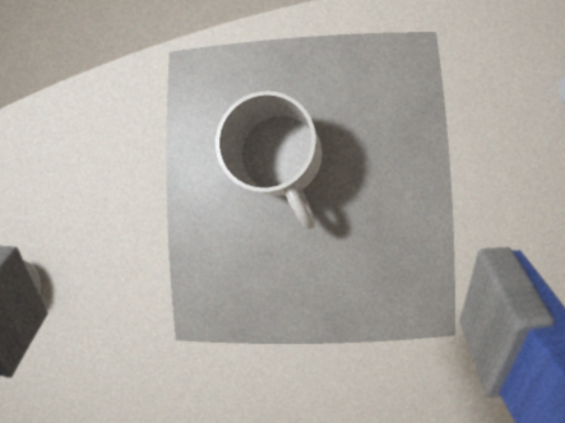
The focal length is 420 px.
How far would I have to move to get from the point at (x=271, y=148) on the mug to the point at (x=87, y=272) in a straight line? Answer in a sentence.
The distance is about 24.3 centimeters.
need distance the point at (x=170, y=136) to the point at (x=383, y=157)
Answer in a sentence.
I get 21.1 centimeters.
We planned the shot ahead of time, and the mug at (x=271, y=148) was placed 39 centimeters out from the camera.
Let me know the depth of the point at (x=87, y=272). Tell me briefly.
42.6 centimeters.
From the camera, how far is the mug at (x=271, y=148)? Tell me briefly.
From what you told me, 39 centimeters.
